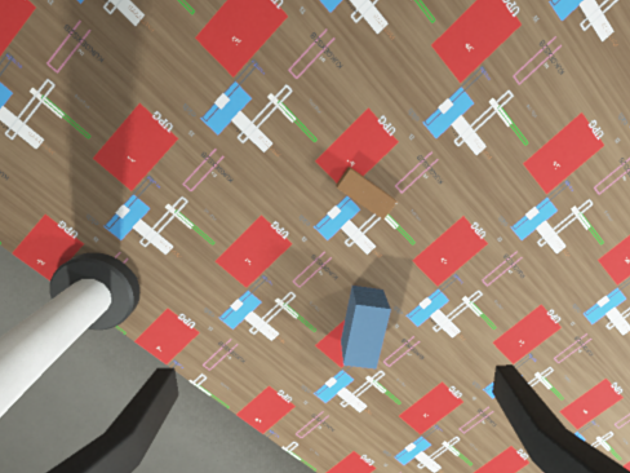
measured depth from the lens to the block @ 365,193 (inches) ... 16
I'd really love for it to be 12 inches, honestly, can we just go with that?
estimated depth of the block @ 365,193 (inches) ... 16
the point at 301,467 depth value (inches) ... 56
